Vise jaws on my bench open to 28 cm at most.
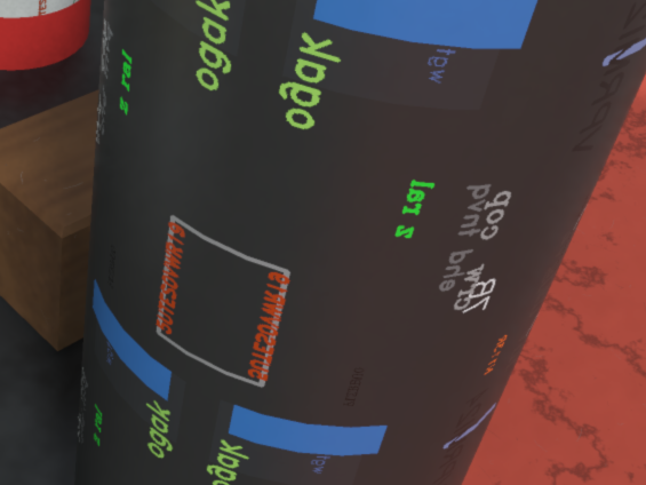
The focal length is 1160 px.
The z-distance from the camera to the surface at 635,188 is 166.4 cm.
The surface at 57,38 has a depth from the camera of 28.9 cm.
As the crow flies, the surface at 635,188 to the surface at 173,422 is 160.5 cm.
